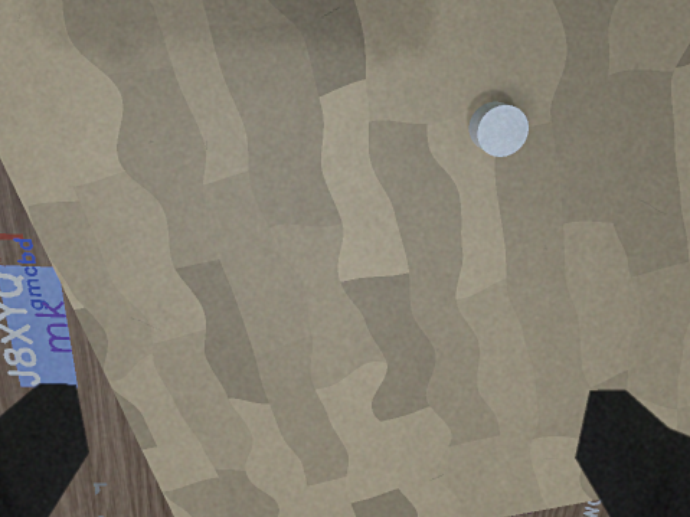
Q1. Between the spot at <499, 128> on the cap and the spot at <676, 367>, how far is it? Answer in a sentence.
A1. It's about 9 in.

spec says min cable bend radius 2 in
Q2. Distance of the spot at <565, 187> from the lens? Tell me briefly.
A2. Somewhere near 12 in.

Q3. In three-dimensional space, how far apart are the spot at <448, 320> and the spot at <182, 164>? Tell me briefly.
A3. Roughly 7 in in a straight line.

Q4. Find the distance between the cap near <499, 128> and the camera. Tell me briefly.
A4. Roughly 11 in.

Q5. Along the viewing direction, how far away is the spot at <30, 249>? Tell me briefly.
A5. About 13 in from the camera.

